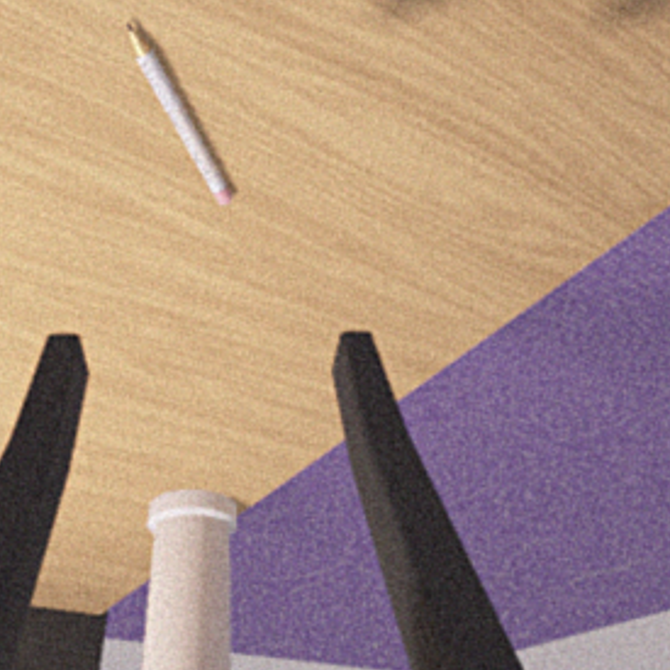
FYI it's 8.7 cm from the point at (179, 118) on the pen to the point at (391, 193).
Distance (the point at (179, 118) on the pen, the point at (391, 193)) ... 8.7 cm
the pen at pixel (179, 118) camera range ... 16.4 cm
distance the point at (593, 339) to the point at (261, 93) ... 126.6 cm
